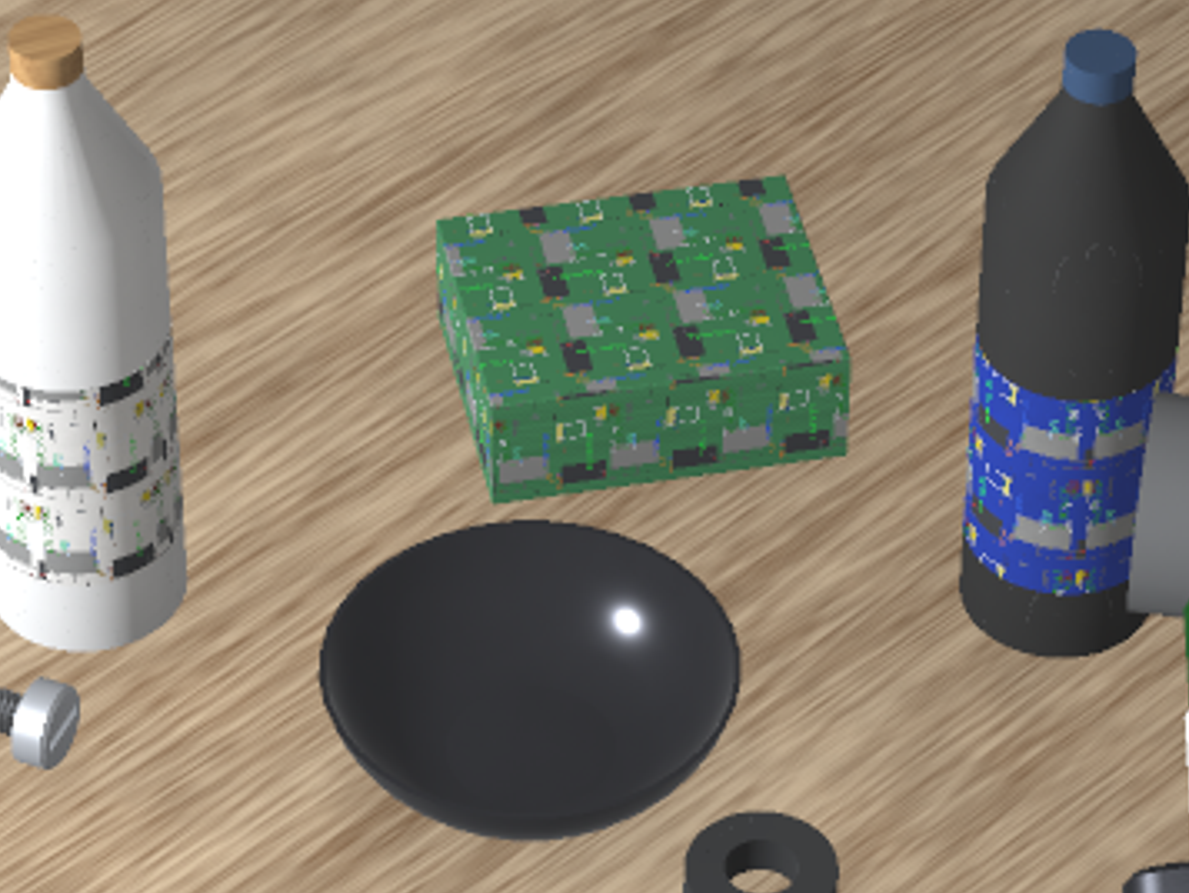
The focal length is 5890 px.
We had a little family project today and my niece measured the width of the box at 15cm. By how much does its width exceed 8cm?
7cm.
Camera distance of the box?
Around 232cm.
